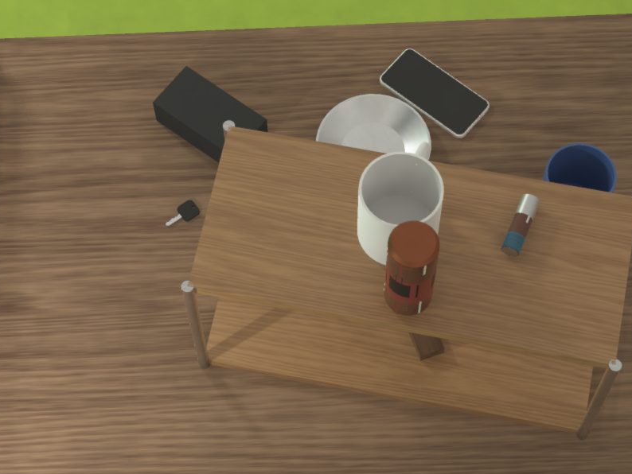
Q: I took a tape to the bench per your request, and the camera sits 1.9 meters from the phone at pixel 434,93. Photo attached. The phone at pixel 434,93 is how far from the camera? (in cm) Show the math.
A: Distance: about 190.0 cm (your figure)
So the depth is 190.0 cm.
